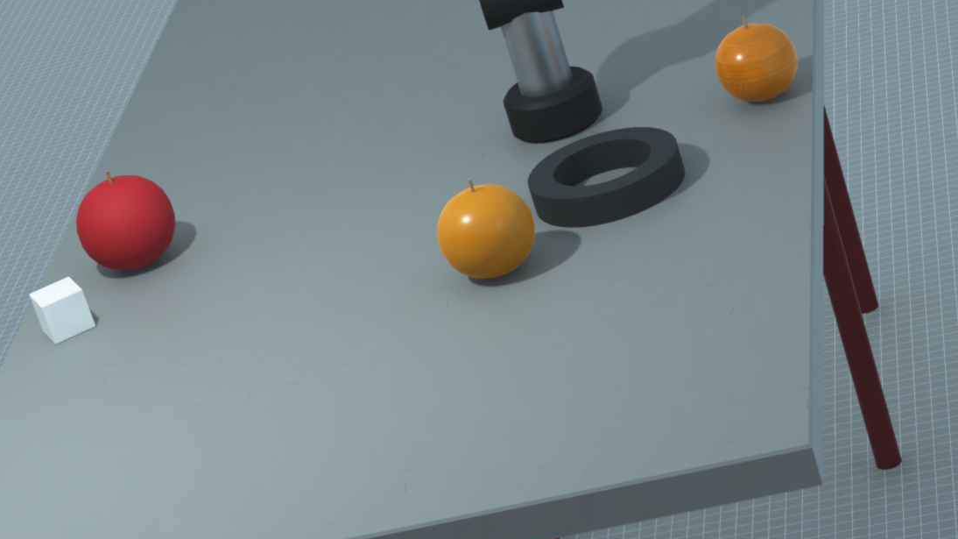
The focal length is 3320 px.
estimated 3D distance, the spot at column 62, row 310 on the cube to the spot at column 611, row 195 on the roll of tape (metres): 0.44
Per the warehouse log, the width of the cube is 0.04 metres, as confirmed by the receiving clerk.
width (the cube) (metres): 0.04
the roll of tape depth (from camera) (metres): 2.54
